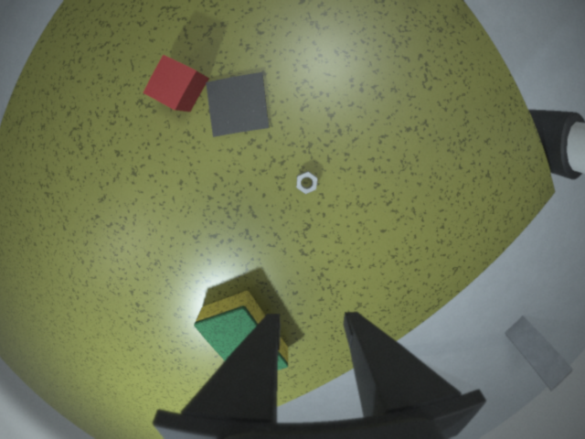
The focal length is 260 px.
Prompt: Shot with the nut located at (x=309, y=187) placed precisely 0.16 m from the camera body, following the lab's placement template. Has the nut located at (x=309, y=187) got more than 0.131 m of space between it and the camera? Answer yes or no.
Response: yes

